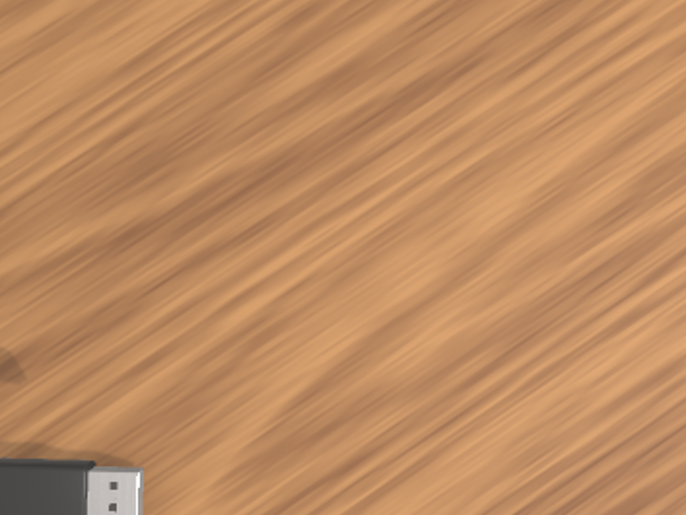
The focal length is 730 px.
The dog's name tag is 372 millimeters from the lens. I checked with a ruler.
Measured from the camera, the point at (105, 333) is 190 millimeters away.
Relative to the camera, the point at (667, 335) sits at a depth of 183 millimeters.
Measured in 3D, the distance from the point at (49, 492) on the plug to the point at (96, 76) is 101 millimeters.
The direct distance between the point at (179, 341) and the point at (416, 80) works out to 89 millimeters.
